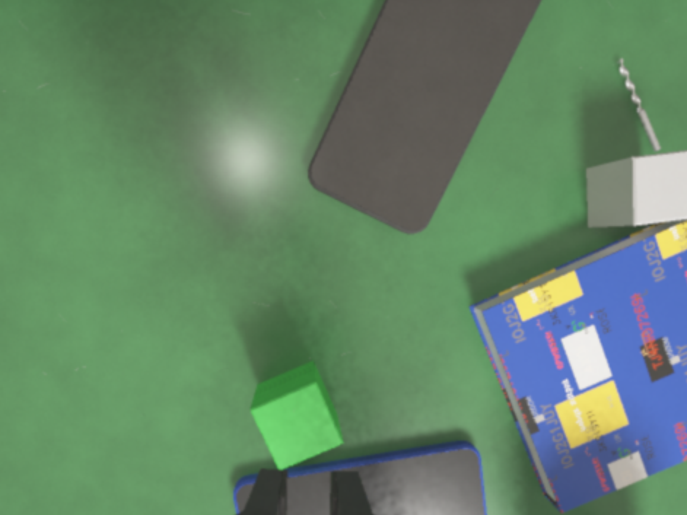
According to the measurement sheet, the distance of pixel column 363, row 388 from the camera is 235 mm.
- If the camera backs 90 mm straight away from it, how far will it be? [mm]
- It works out to 325 mm.
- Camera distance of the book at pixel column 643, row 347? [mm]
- The book at pixel column 643, row 347 is at a depth of 234 mm.
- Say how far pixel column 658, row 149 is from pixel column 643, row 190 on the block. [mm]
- From pixel column 643, row 190 on the block to pixel column 658, row 149 it is 51 mm.
